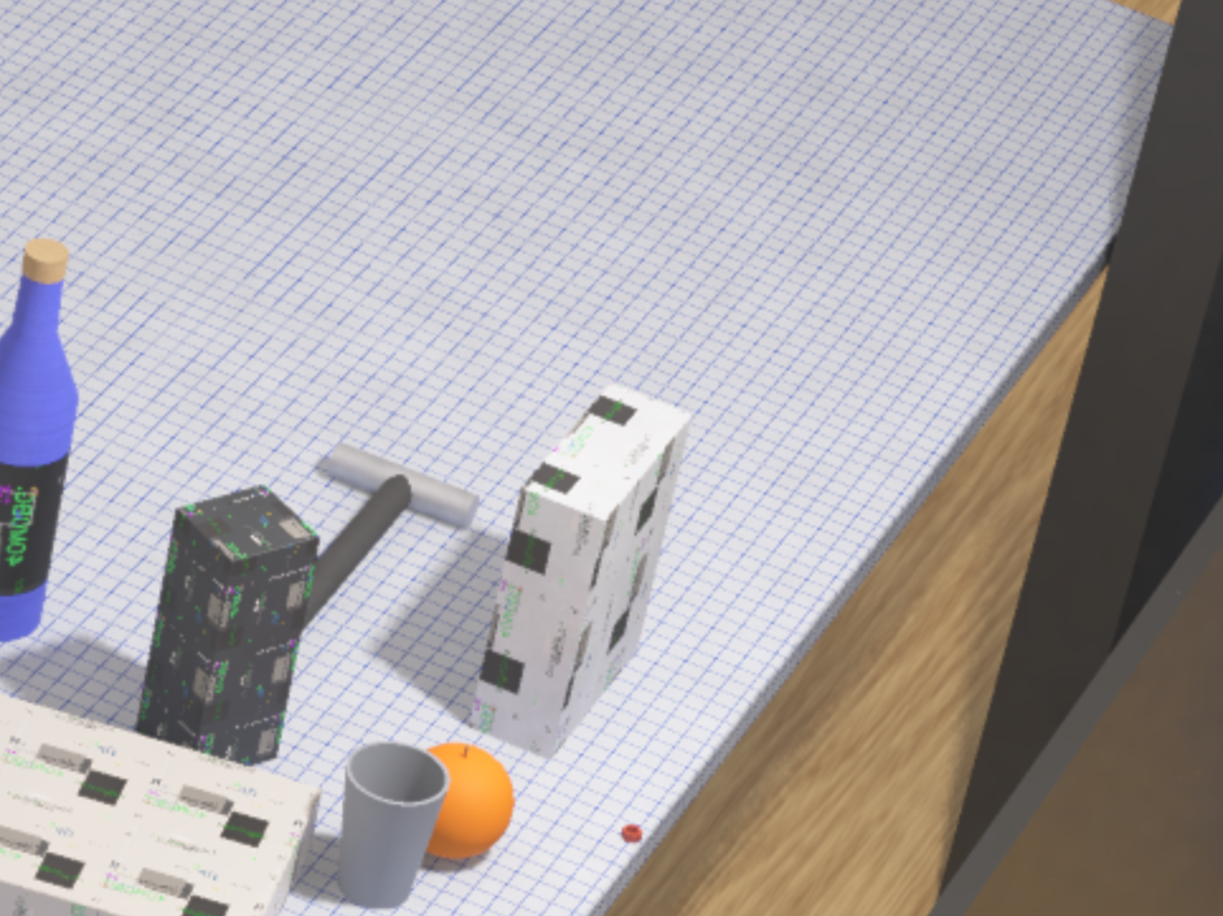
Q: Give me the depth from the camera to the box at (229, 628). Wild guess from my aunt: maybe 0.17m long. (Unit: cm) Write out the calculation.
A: Physical size ≈ 18.4 cm
Edges: (204, 752), (254, 488)
Size in the image = √((254 − 204)² + (752 − 488)²) = 269 px
Focal length ≈ 7060 px
Distance = focal length × physical size ÷ size in the image = 7060 × 18.4 ÷ 269 = 482.9 cm
